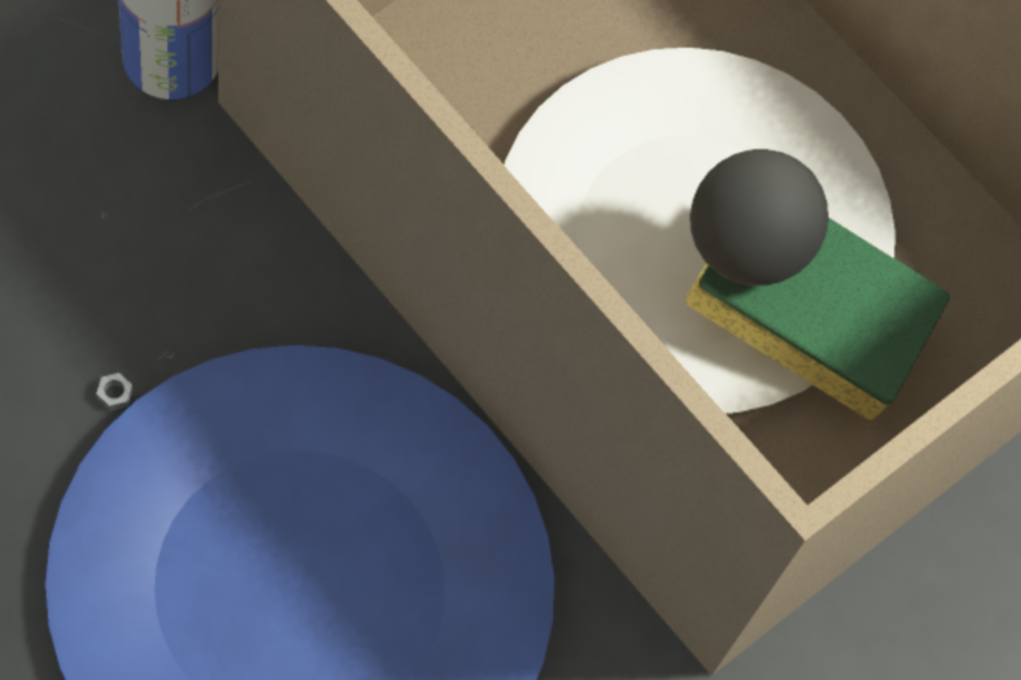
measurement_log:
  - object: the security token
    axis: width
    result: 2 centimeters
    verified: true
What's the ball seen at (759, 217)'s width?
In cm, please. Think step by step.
Distance ≈ 128.2 cm
Endpoints: (690, 217), (828, 217)
Span in pixels = 828 - 690 = 138 px
Focal length ≈ 2660 px
Physical span = distance * span in pixels / focal length = 128.2 * 138 / 2660 = 6.7 cm
